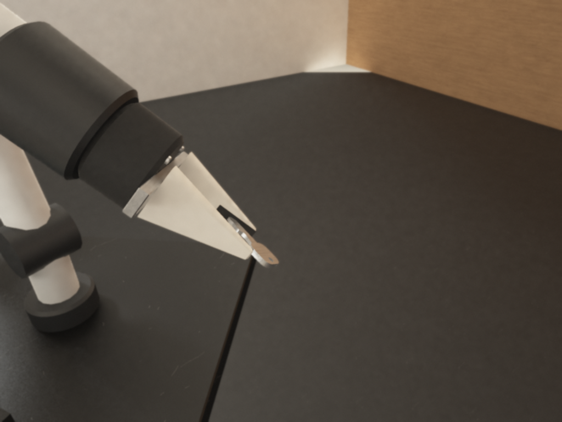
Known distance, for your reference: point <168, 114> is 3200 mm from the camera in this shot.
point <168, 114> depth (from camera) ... 3200 mm
